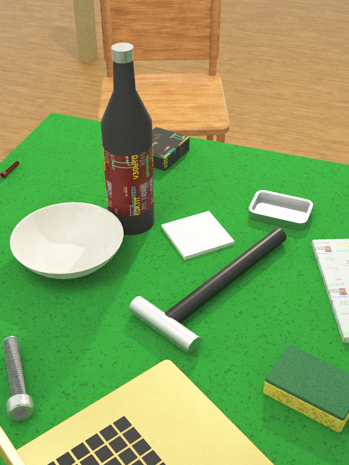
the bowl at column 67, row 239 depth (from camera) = 1.021 m.
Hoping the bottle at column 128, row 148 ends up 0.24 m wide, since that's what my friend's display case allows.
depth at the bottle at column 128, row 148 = 0.935 m.
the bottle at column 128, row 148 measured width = 0.074 m.
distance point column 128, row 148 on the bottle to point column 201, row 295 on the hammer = 0.238 m.
